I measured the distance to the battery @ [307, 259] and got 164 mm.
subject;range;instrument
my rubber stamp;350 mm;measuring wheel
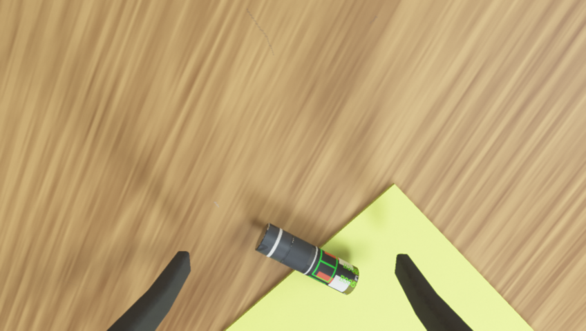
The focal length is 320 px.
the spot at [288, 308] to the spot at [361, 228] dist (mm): 66
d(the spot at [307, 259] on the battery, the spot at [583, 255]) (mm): 163
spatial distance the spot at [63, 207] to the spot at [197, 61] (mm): 111
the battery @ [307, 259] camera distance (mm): 164
